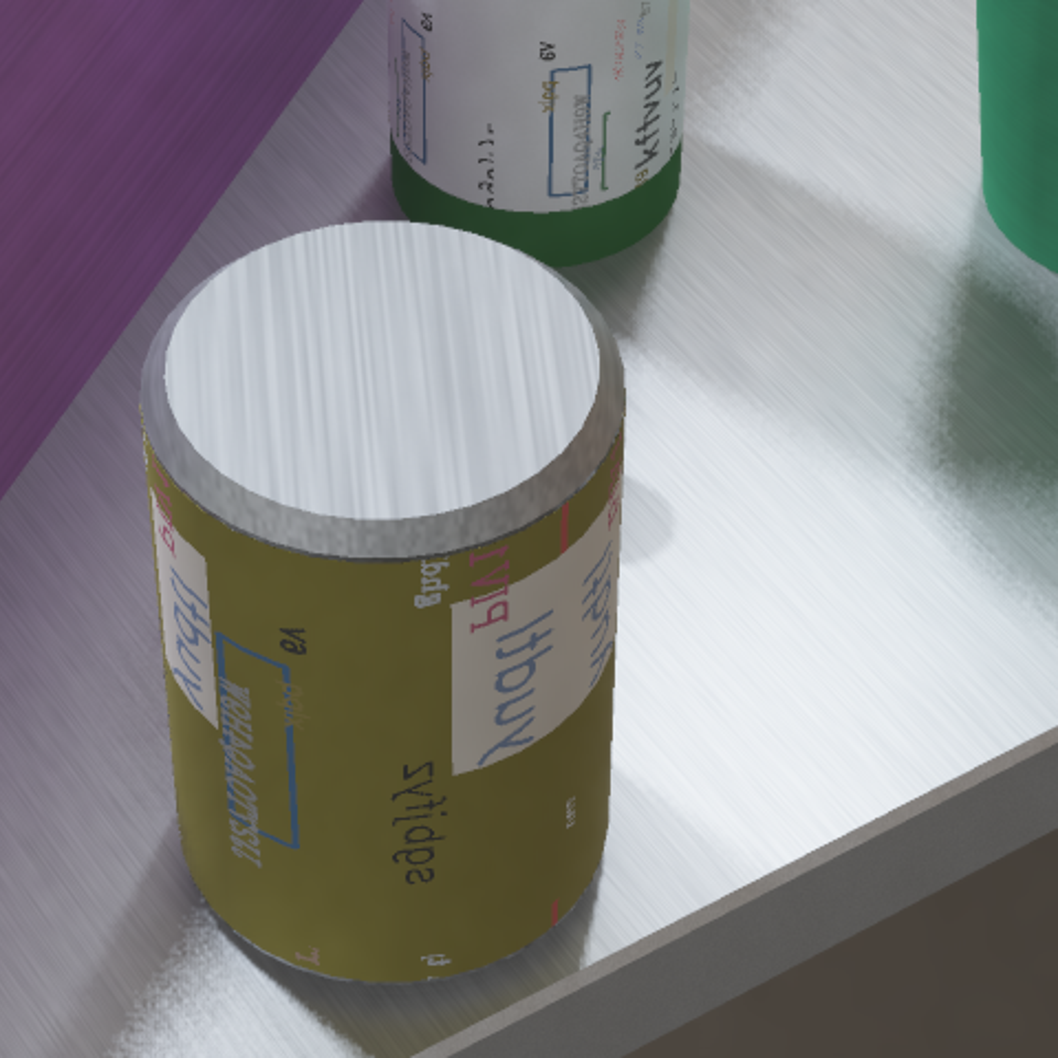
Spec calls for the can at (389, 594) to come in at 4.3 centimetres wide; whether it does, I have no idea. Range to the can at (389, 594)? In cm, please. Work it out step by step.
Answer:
Actual span ≈ 7.1 cm
Edge pixels: (159, 602), (616, 602)
Apparent span = 616 - 159 = 457 px
Focal length ≈ 3660 px
Depth = focal length · actual span / apparent span = 3660 · 7.1 / 457 = 56.9 cm
